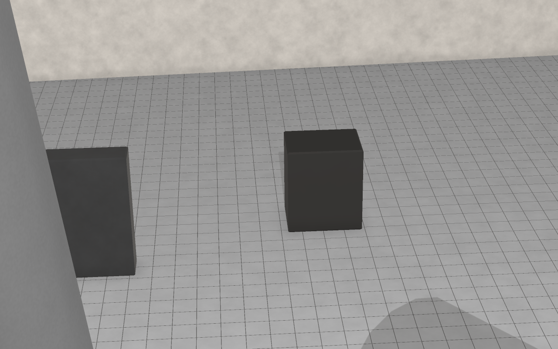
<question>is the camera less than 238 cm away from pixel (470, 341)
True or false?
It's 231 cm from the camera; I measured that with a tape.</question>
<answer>true</answer>
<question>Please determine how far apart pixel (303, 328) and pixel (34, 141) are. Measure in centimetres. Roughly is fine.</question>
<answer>215 cm</answer>
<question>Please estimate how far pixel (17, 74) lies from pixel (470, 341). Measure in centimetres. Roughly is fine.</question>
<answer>215 cm</answer>
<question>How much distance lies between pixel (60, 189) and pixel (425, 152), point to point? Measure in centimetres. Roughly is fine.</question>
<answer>116 cm</answer>
